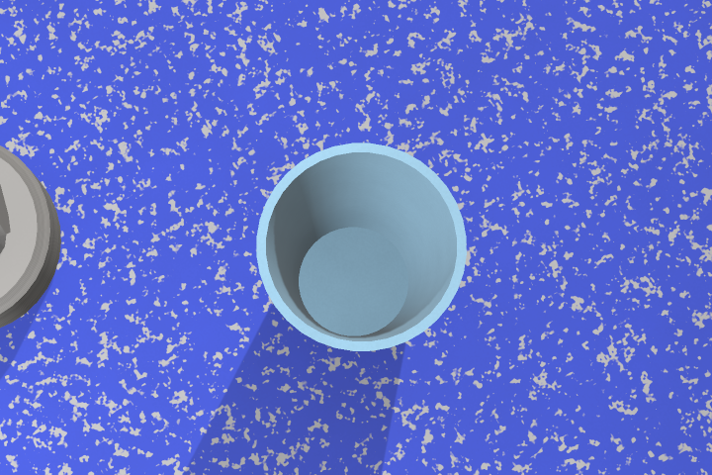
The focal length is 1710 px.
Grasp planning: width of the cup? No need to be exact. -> 7cm
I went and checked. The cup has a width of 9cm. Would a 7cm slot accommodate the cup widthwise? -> no
